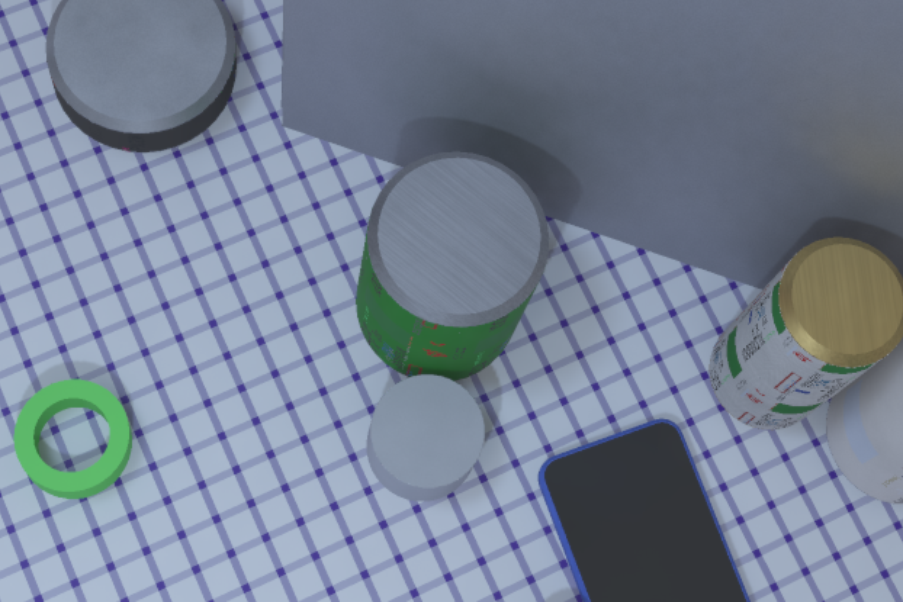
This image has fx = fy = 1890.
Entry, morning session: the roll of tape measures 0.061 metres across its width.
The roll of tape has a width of 0.061 metres.
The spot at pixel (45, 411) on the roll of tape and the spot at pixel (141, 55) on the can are 0.204 metres apart.
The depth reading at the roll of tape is 1.014 metres.
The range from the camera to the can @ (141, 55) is 1.065 metres.
